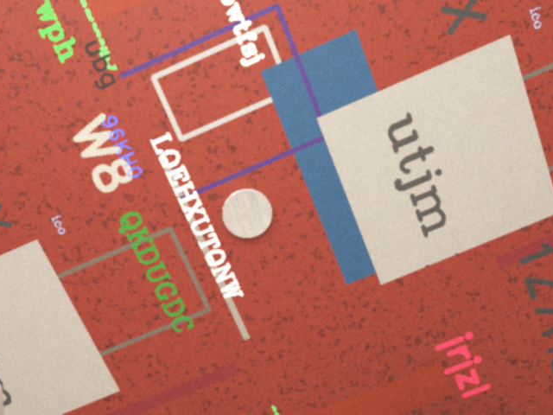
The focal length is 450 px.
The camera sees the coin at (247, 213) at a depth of 7 in.
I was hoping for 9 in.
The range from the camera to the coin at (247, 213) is 7 in.
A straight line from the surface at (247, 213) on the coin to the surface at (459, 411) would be 5 in long.
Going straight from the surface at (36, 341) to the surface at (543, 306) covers 9 in.
